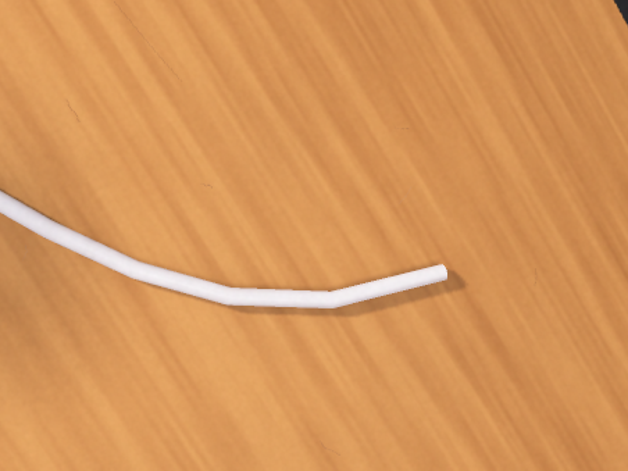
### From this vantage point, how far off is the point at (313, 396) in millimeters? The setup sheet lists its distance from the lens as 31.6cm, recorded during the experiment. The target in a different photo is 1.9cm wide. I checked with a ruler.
From what you told me, 316 mm.

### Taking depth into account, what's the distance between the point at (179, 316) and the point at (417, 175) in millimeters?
Straight line: 99 mm.

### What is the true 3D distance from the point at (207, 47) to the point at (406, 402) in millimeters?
It comes to 144 mm.

